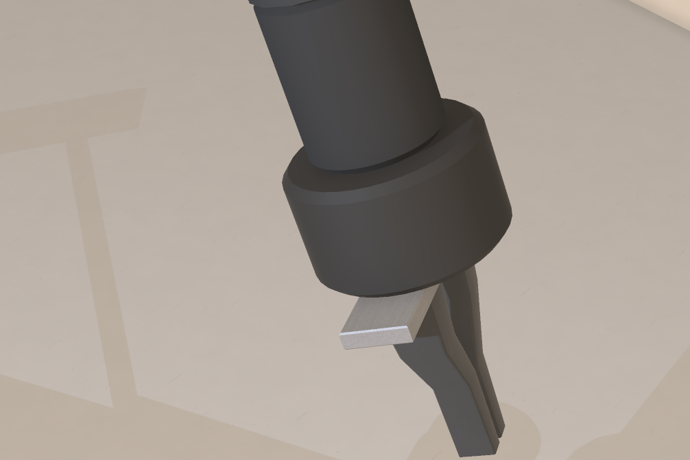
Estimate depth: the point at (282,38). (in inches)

Roughly 17.2 in

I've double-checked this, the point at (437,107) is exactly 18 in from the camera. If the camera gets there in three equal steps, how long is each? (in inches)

6 in

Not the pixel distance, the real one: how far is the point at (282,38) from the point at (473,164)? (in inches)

Roughly 2.7 in

